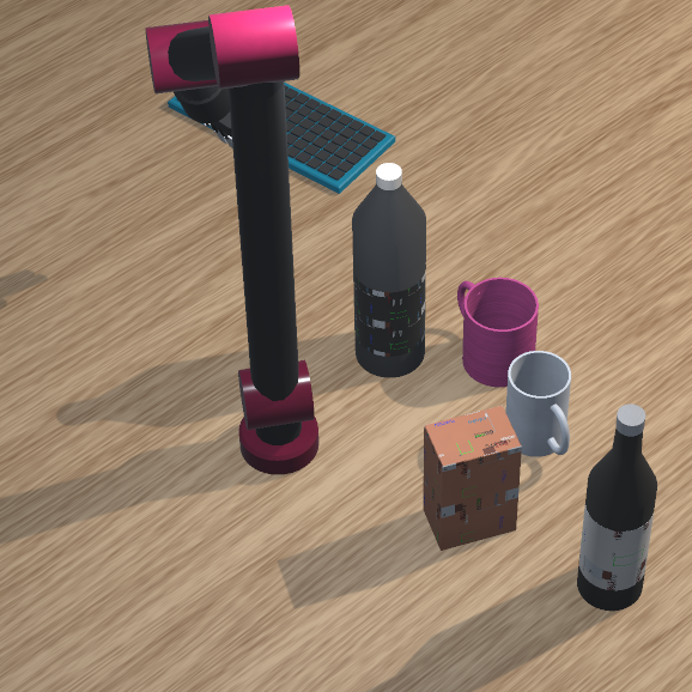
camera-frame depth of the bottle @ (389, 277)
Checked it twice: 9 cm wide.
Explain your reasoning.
Physical span ≈ 9.0 cm (given)
Edge pixels: (353, 270), (425, 270)
Apparent span = 425 - 353 = 72 px
Focal length ≈ 2060 px
Depth = focal length × physical span / apparent span = 2060 × 9.0 / 72 = 257.5 cm
